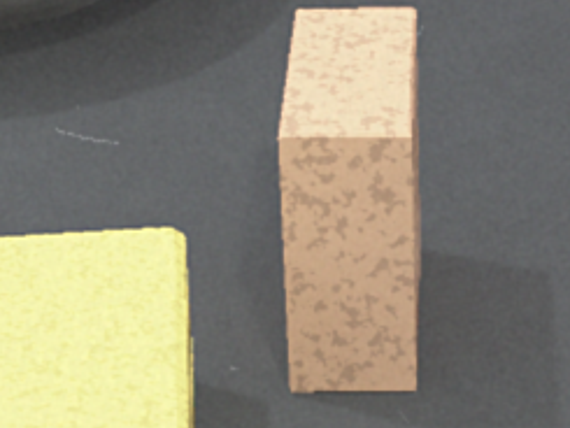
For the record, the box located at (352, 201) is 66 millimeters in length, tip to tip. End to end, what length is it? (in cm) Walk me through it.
Physical span ~ 6.6 cm (given)
No estimate is needed, so the answer is 6.6 cm.
